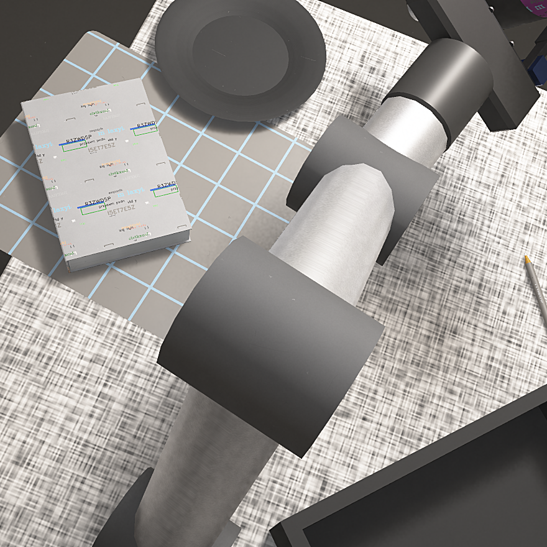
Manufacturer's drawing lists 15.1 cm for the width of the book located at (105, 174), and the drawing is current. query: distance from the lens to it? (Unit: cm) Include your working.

Actual size ≈ 15.1 cm (given)
Edge pixels: (44, 189), (166, 154)
Size in pixels = √((166 − 44)² + (189 − 154)²) = 127 px
Focal length ≈ 830 px
Distance from the camera = focal length × actual size / size in pixels = 830 × 15.1 / 127 = 98.7 cm
